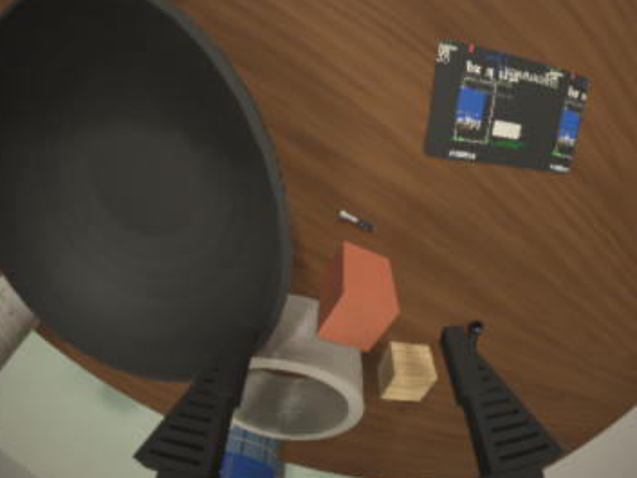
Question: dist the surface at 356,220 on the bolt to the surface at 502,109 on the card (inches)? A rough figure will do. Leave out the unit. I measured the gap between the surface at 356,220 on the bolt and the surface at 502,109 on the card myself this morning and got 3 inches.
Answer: 3

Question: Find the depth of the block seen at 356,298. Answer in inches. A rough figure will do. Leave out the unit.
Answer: 5

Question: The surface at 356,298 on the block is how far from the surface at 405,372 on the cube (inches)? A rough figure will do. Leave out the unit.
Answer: 3

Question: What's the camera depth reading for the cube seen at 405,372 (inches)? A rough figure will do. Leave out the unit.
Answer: 6

